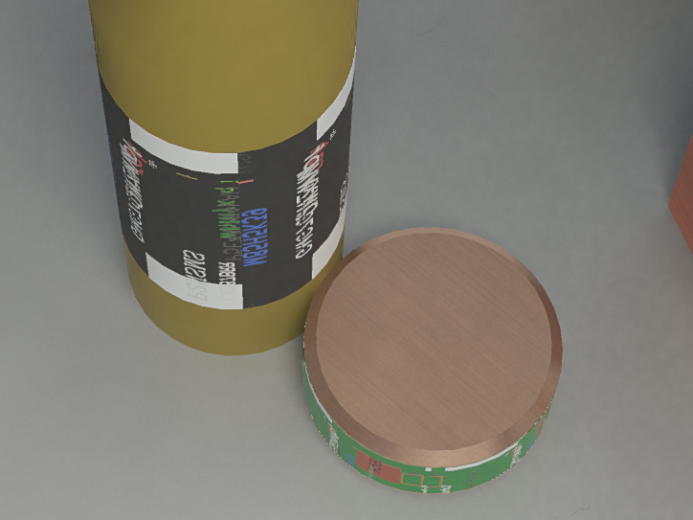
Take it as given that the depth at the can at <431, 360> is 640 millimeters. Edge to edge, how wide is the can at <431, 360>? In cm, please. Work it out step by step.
Depth ≈ 64.0 cm (from the question)
Endpoints: (302, 360), (561, 360)
Apparent size = 561 - 302 = 259 px
Focal length ≈ 2180 px
True size = depth × apparent size / focal length = 64.0 × 259 / 2180 = 7.6 cm
